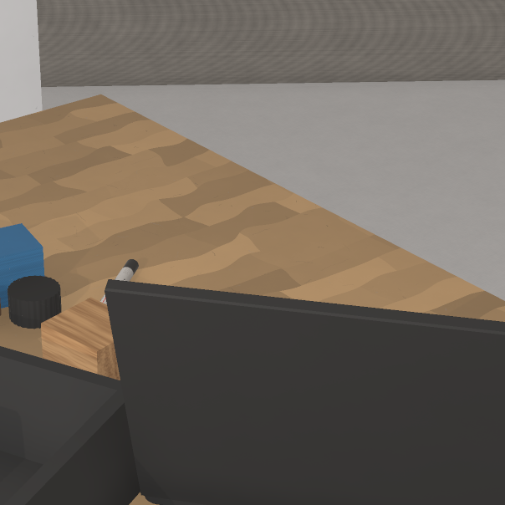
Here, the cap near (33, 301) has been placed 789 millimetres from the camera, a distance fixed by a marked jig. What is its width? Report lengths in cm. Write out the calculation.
Distance ≈ 78.9 cm (given)
Endpoints: (9, 303), (60, 300)
Apparent span = √((60 - 9)² + (303 - 300)²) = 51 px
Focal length ≈ 1420 px
True span = distance × apparent span / focal length = 78.9 × 51 / 1420 = 2.8 cm
